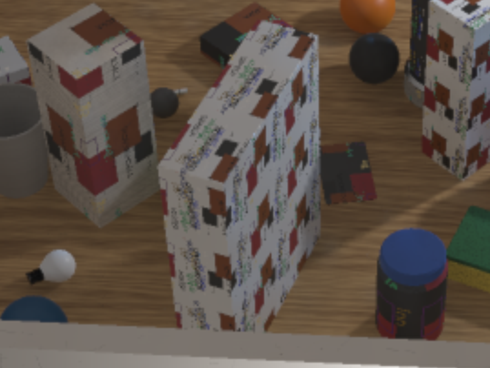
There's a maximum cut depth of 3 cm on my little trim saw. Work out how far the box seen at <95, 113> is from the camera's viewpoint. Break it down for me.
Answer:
Real span ≈ 10.7 cm
Edges: (44, 125), (150, 105)
Span in the image = √((150 - 44)² + (125 - 105)²) = 108 px
Focal length ≈ 1540 px
Distance from the camera = focal length × real span / span in the image = 1540 × 10.7 / 108 = 152.6 cm
